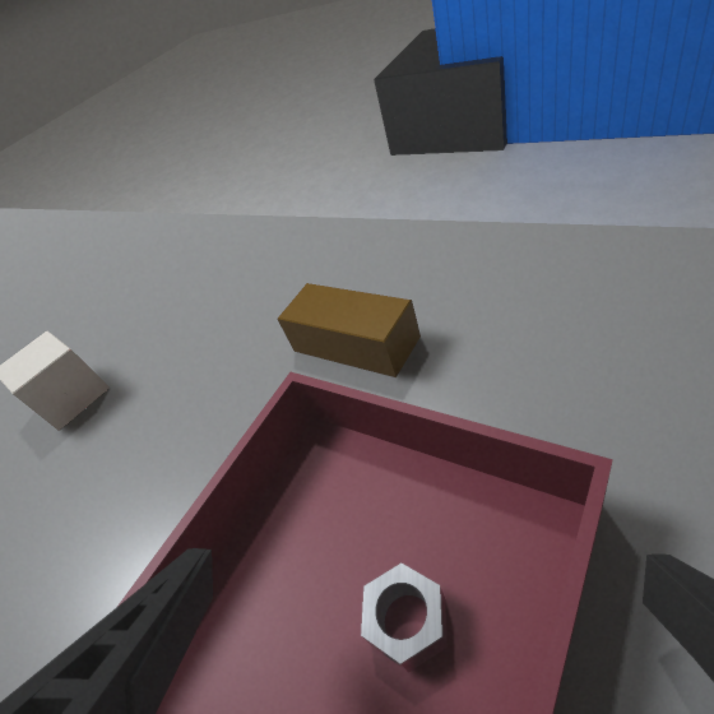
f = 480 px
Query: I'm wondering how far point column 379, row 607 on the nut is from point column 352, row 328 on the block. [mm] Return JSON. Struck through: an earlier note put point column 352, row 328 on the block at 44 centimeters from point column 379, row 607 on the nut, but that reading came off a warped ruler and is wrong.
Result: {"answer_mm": 94}
